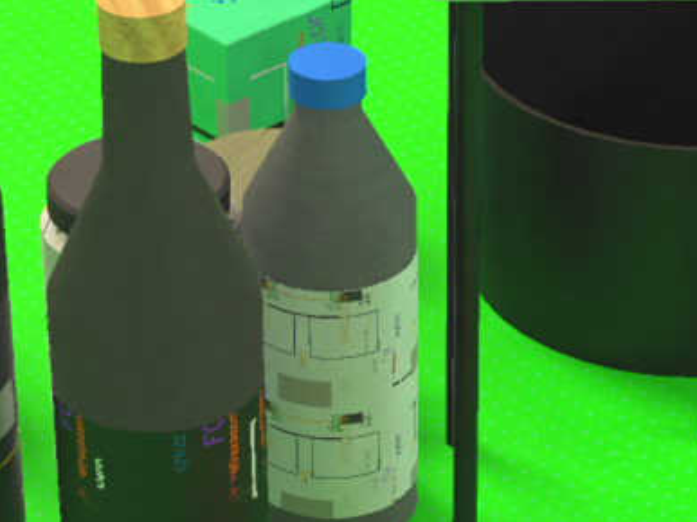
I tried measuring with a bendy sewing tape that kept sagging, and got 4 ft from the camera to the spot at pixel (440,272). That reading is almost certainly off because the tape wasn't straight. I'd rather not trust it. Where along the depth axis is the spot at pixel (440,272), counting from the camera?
5.5 ft
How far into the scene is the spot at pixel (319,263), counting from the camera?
4.6 ft
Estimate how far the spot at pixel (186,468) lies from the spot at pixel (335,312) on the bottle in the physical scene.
0.5 ft
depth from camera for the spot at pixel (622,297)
5.2 ft
